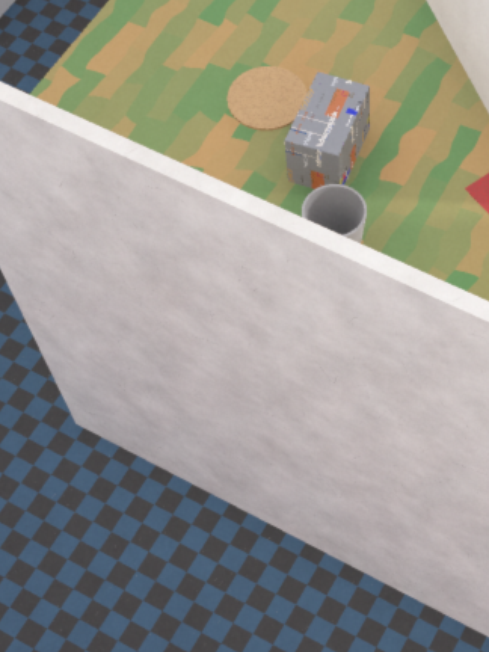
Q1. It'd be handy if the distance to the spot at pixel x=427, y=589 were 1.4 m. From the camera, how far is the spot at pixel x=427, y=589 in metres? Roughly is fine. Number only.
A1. 1.9

